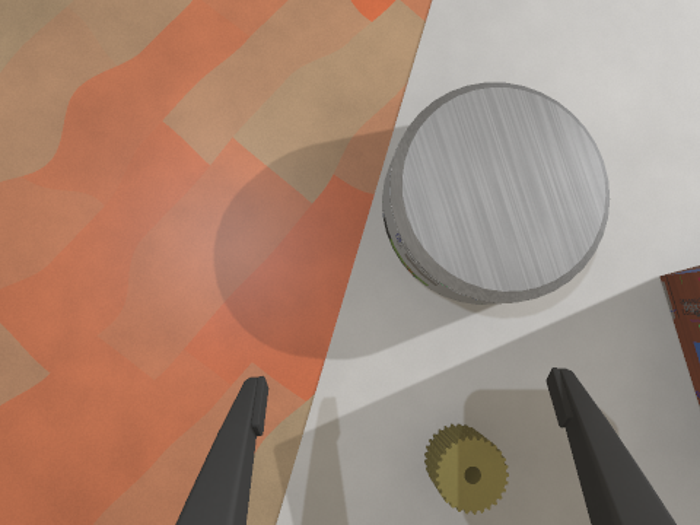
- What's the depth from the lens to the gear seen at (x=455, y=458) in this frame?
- approximately 181 mm
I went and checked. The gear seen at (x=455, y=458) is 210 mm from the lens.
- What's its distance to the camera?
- 210 mm
